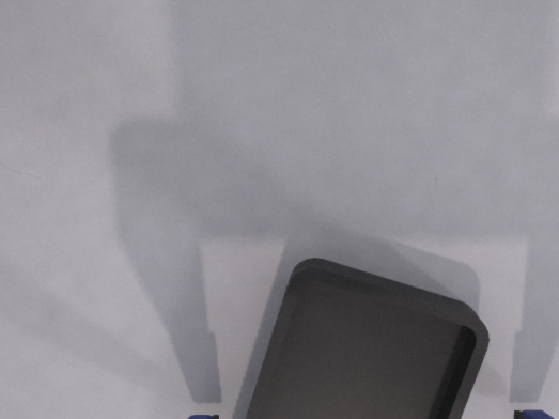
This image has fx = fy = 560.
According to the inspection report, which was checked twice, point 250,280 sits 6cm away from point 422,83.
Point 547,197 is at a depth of 12cm.
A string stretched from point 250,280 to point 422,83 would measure 6cm.
